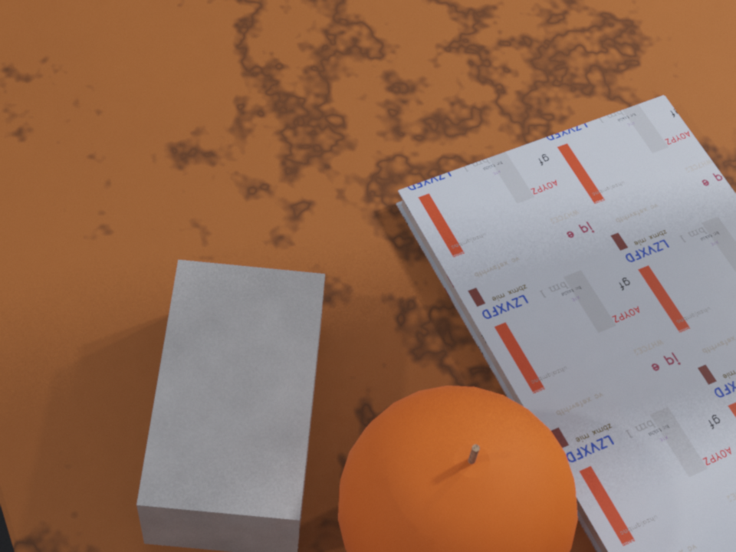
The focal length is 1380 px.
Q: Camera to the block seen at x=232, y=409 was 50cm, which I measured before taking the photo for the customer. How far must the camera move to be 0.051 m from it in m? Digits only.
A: 0.449
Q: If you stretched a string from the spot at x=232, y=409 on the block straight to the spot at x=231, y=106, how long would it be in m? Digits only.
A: 0.173
